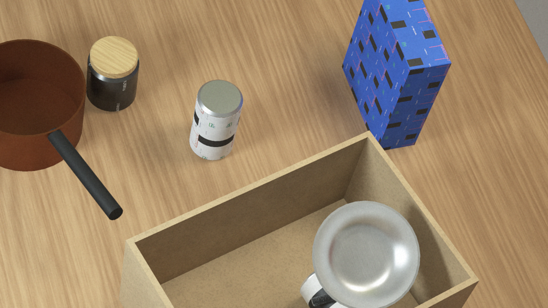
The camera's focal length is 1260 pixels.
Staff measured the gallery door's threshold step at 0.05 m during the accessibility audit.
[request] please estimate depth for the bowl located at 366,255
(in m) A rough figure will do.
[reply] ~1.7 m
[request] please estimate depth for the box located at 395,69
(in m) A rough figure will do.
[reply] ~1.8 m
